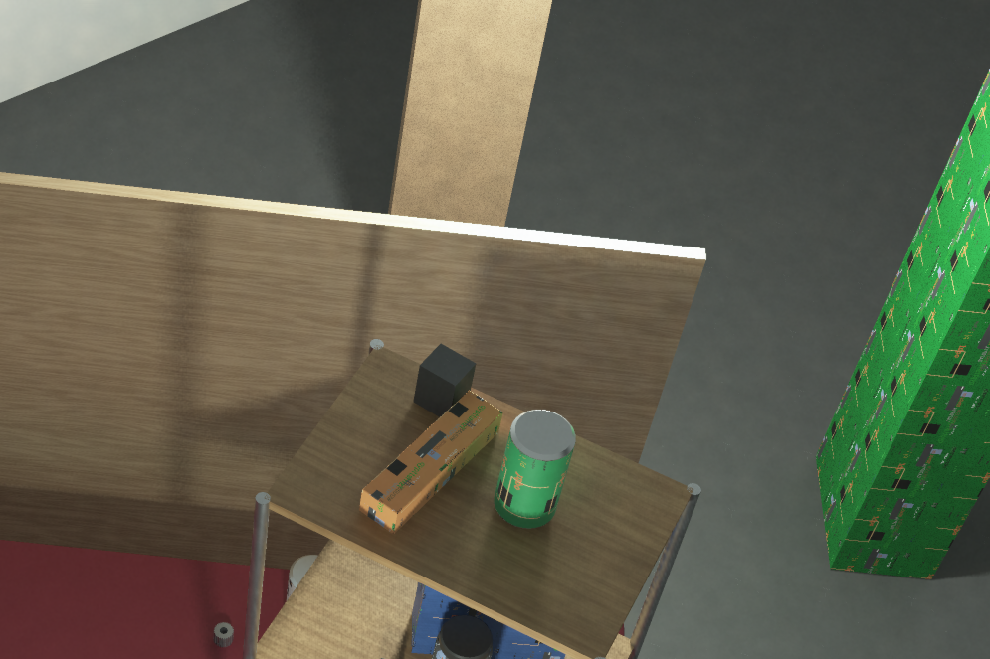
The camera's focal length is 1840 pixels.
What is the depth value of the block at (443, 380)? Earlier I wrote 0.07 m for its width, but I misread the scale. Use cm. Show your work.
Actual size ≈ 5.5 cm
Edge pixels: (419, 368), (464, 394)
Size in the image = √((464 − 419)² + (394 − 368)²) = 52 px
Distance from the camera = focal length × actual size ÷ size in the image = 1840 × 5.5 ÷ 52 = 194.6 cm
